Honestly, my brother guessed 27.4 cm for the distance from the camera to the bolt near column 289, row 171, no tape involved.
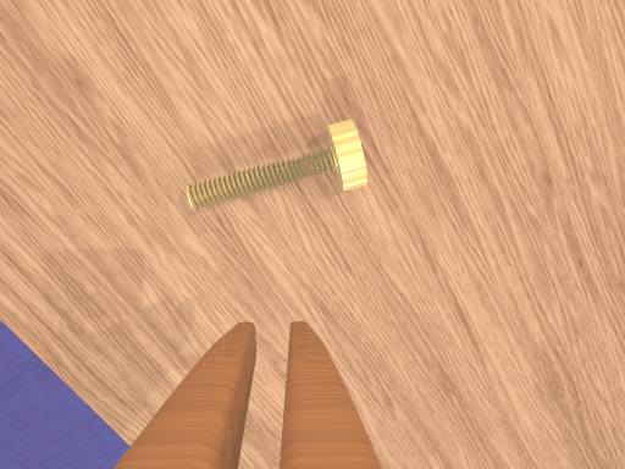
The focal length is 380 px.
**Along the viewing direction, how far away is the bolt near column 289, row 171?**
The camera is separated from the bolt near column 289, row 171 by 21.8 cm.

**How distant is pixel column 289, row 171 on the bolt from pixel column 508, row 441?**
The distance from pixel column 289, row 171 on the bolt to pixel column 508, row 441 is 29.9 cm.

